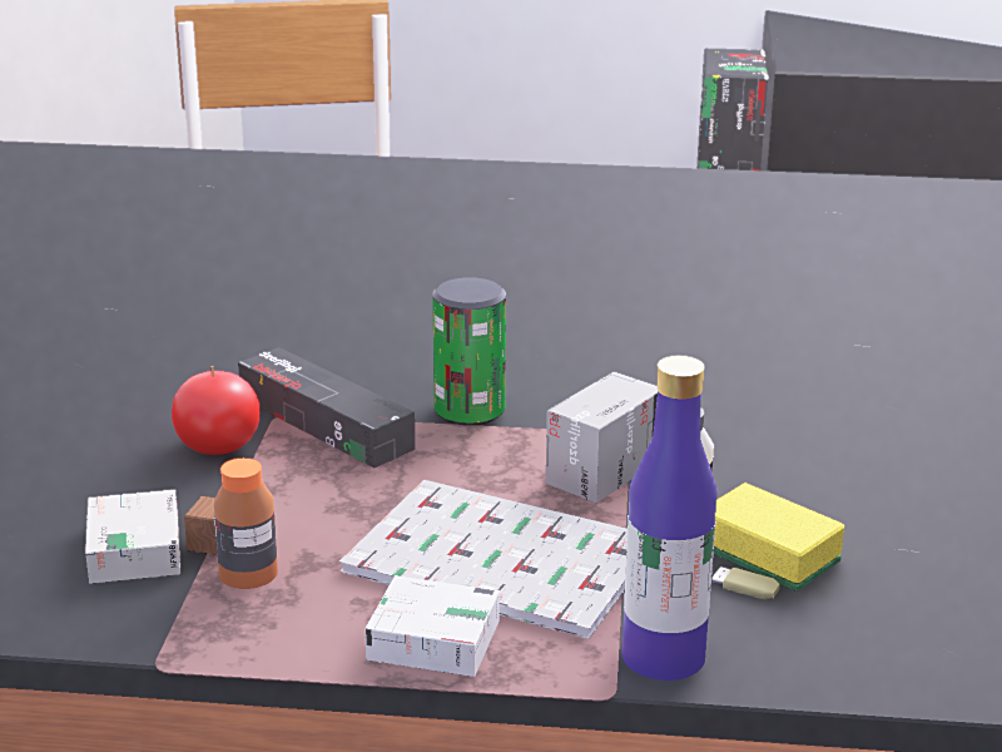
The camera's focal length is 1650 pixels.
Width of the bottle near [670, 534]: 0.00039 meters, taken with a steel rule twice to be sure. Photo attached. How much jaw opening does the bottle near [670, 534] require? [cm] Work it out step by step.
0.00039 meters can't be right, so I'll go by the picture.
Depth ~ 112.2 cm
Edges: (629, 515), (714, 521)
Apparent size = sqrt((714 - 629)**2 + (521 - 515)**2) = 85 px
True size = depth * apparent size / focal length = 112.2 * 85 / 1650 = 5.8 cm
